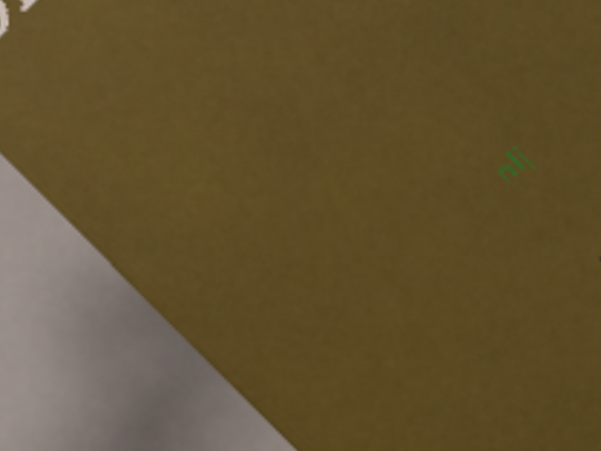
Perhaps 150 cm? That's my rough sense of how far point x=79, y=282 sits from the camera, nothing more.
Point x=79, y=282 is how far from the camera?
About 15.8 cm.
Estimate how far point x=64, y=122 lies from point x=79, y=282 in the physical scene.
About 4.1 cm.
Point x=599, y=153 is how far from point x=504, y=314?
About 2.9 cm.
